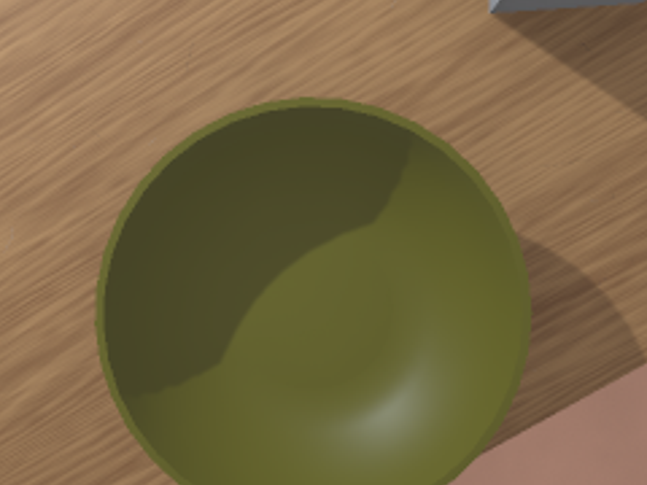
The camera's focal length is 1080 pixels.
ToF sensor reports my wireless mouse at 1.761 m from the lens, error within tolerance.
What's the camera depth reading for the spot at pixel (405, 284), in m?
0.402 m.
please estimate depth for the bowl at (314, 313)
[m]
0.403 m.
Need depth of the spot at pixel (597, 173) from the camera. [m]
0.405 m.
